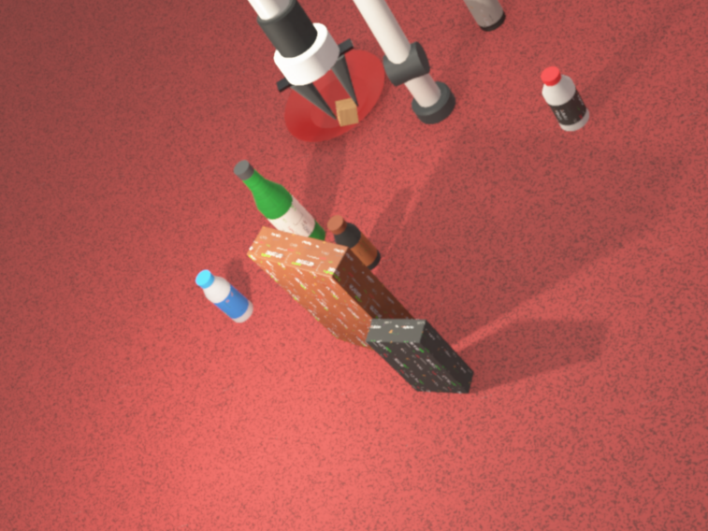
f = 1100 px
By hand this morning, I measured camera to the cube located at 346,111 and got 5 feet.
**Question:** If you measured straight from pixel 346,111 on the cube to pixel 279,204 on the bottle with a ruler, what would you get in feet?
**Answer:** Straight line: 1 foot.

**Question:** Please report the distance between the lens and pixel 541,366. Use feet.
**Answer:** 5 feet.

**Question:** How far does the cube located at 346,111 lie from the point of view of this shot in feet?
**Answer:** The depth is 5 feet.

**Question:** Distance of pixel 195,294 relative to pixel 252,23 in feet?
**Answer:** Straight line: 2 feet.

